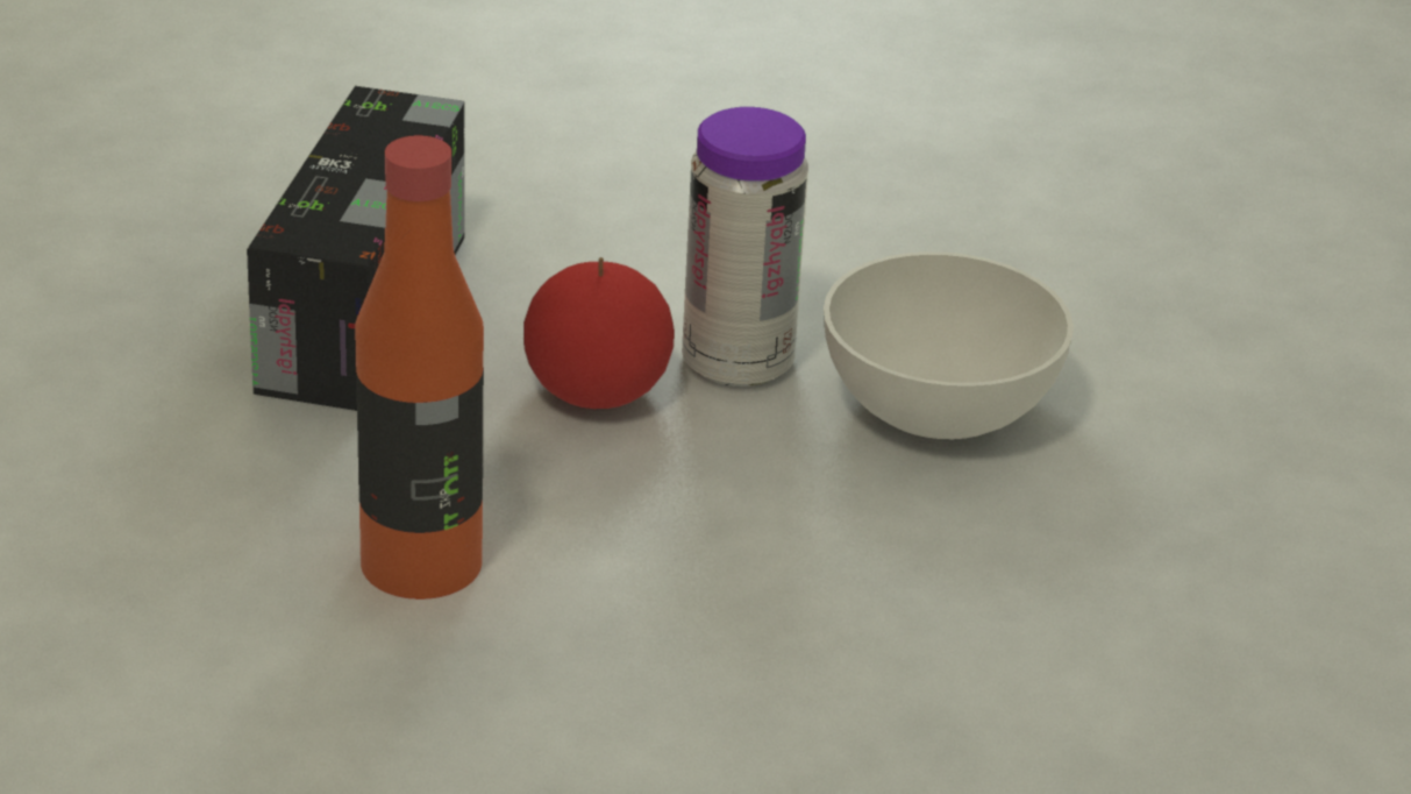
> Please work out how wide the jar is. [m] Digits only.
0.06
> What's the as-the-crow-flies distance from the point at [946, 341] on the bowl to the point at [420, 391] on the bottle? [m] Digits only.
0.37
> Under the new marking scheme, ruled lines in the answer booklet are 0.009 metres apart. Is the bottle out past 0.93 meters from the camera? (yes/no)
Yes
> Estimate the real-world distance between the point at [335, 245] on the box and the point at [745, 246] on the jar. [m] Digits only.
0.21
